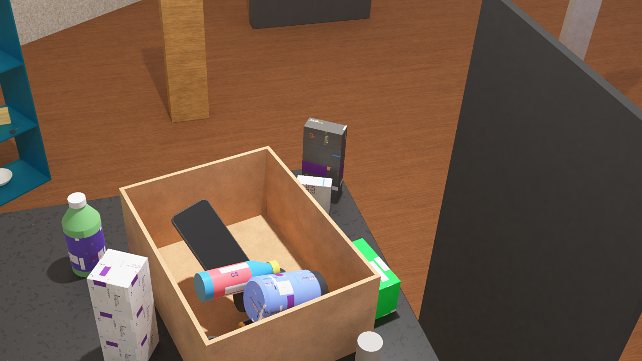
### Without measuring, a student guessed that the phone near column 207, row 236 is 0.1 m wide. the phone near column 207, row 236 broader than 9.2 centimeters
no

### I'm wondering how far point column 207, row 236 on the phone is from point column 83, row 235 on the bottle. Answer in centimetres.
23.3 centimeters

